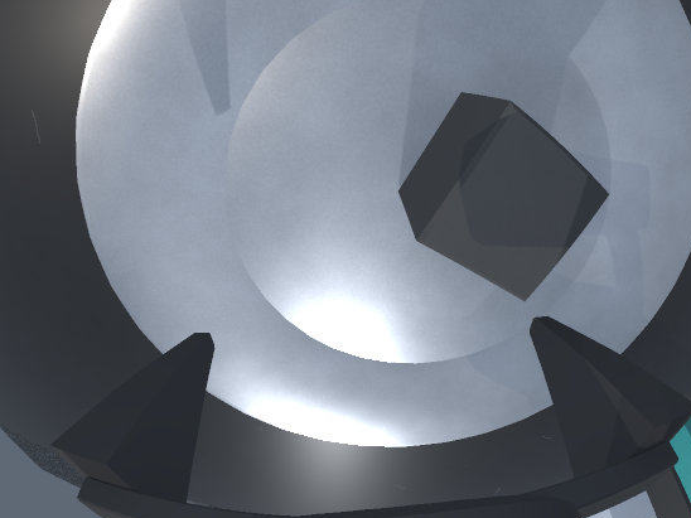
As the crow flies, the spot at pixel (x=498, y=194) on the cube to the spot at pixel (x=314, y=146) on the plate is 5.9 centimeters.
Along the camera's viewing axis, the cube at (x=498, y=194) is 6.9 centimeters out.
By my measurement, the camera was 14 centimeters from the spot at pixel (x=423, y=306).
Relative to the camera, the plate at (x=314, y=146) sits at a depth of 10.8 centimeters.
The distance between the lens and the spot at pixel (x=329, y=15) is 8.6 centimeters.
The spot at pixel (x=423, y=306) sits 14 centimeters from the camera.
